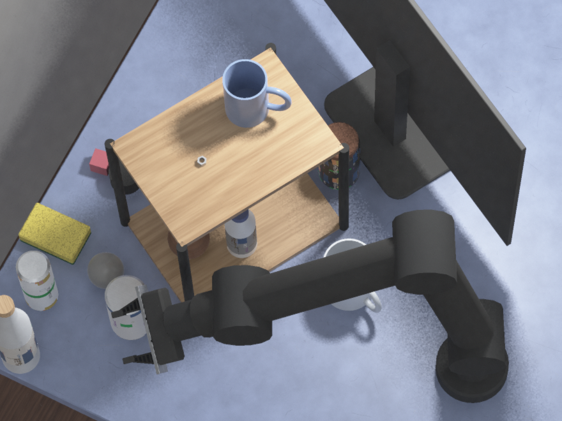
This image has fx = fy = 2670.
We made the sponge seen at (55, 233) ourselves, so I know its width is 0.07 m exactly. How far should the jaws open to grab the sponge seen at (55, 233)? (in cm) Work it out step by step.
Physical size = 7.0 cm (as stated)
So the width is 7.0 cm.
